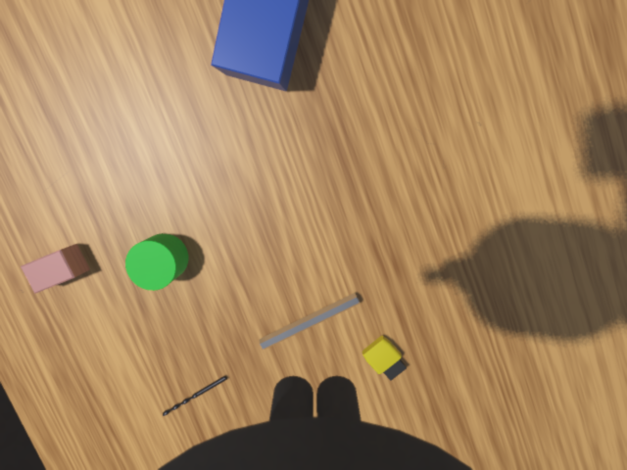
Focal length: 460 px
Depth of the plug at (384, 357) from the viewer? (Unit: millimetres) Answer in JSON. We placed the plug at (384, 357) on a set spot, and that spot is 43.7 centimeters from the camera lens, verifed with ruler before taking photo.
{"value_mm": 437}
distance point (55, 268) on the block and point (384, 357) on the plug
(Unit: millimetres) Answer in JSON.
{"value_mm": 315}
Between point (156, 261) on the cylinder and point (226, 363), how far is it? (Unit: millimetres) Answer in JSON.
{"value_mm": 129}
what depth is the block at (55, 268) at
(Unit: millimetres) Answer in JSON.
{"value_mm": 417}
